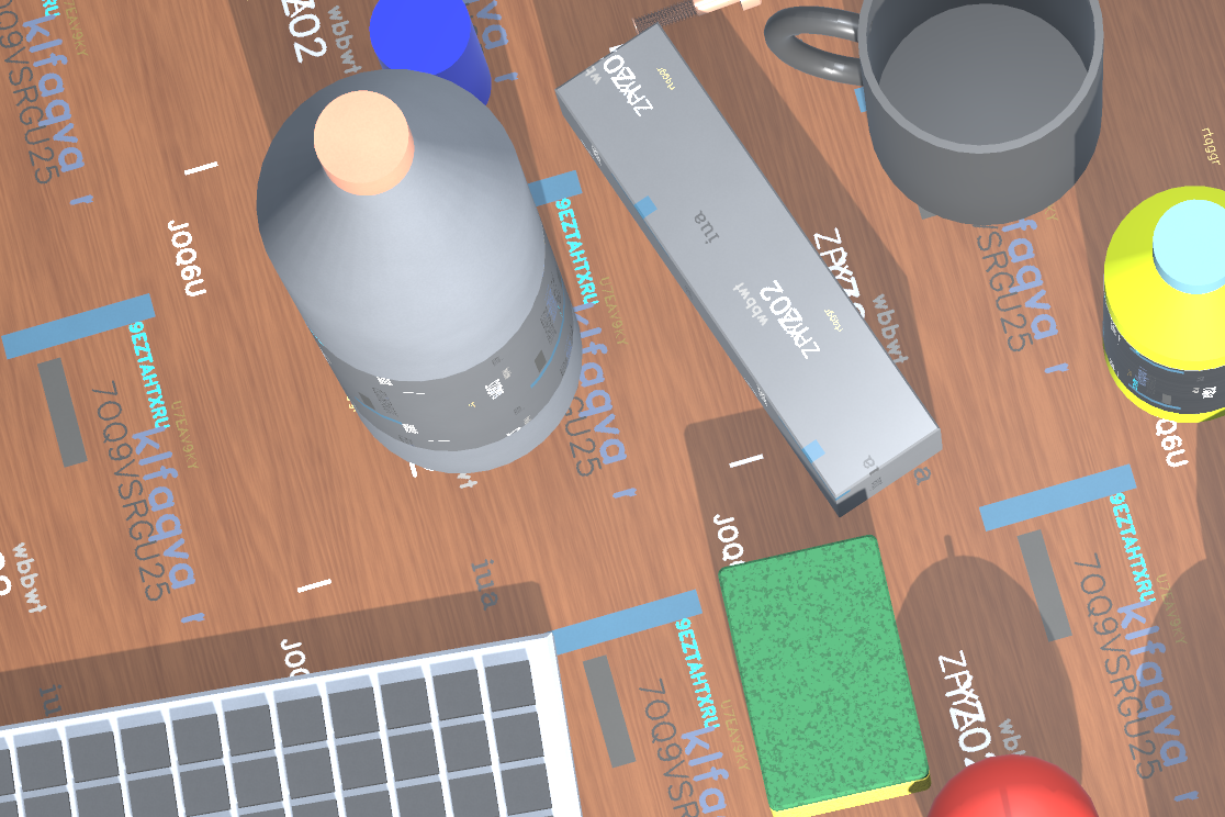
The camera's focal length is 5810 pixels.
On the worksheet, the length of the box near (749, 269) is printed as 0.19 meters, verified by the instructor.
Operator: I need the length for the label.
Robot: 0.19 meters
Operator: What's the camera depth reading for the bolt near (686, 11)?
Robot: ~2.17 meters
